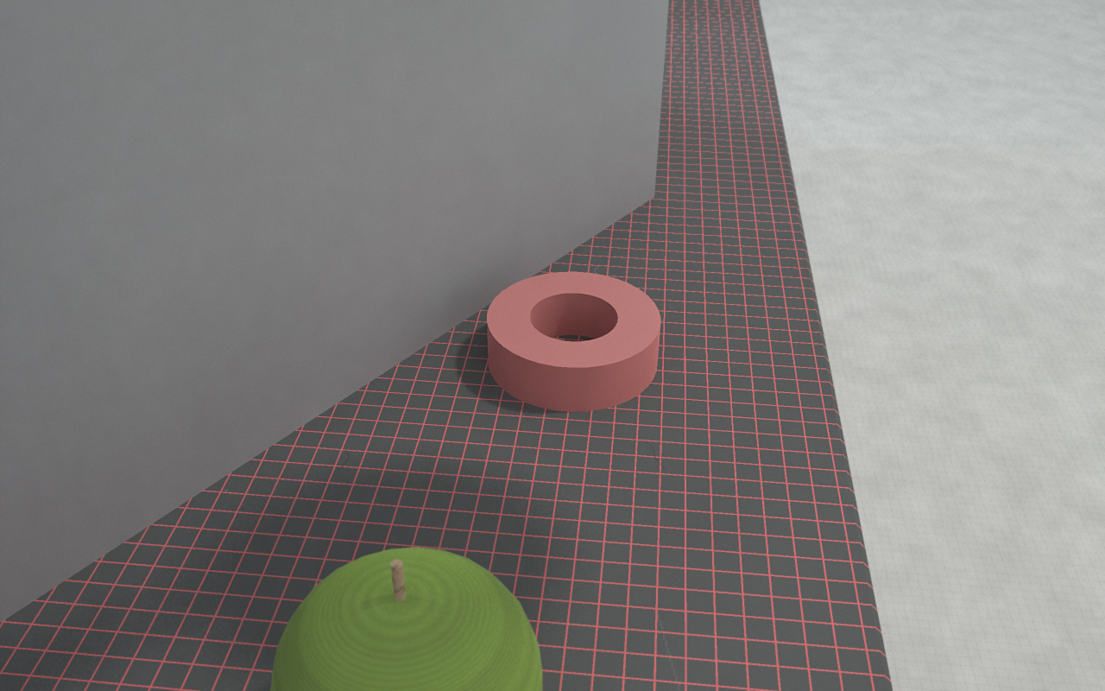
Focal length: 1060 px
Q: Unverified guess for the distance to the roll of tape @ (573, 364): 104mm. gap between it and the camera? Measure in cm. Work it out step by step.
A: Physical size ≈ 6.0 cm
Opposite edges: (488, 342), (659, 342)
Size in the image = 659 - 488 = 171 px
Depth = focal length · physical size / size in the image = 1060 · 6.0 / 171 = 37.2 cm
